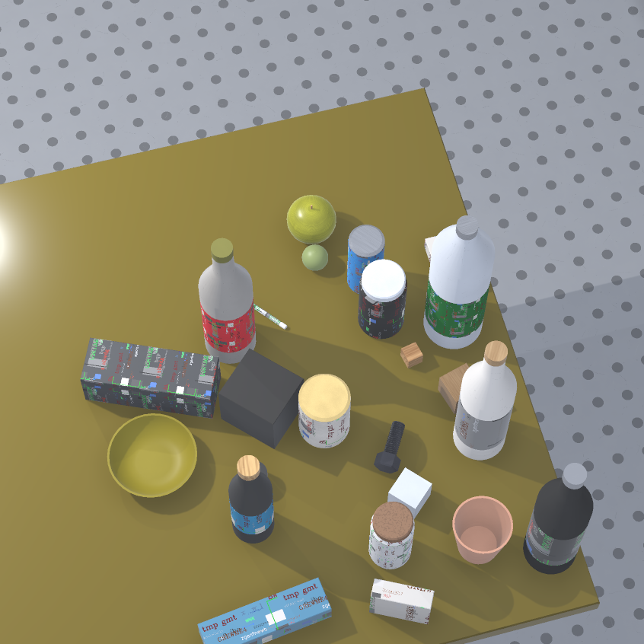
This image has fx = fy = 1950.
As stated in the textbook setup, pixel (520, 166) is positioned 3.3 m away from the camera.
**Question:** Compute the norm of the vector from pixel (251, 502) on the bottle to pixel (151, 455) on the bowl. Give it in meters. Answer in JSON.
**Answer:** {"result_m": 0.22}

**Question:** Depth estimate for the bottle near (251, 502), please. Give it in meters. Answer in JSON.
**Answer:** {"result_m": 2.32}

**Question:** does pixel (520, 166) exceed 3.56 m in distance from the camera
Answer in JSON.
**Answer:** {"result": false}

